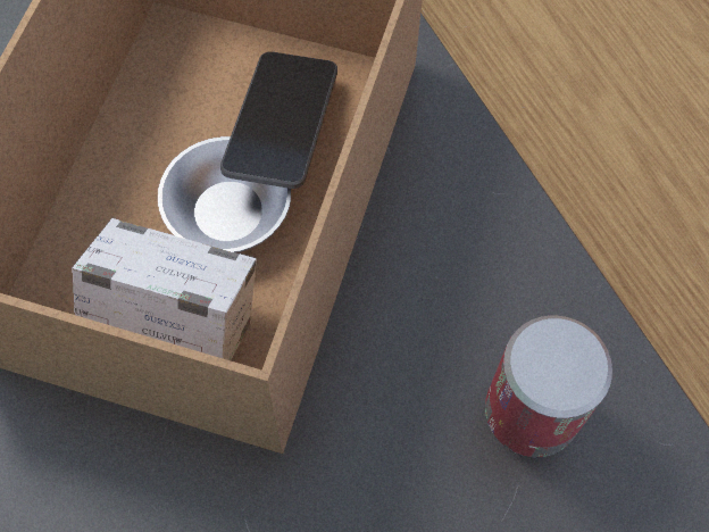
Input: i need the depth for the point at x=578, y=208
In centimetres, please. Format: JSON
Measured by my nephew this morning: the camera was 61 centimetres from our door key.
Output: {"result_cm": 162.6}
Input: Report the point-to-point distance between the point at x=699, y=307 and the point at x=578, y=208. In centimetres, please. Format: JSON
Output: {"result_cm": 24.3}
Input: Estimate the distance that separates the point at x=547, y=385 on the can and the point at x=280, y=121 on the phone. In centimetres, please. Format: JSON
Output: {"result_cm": 32.6}
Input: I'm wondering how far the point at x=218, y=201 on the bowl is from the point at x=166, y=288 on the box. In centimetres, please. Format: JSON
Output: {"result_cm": 14.5}
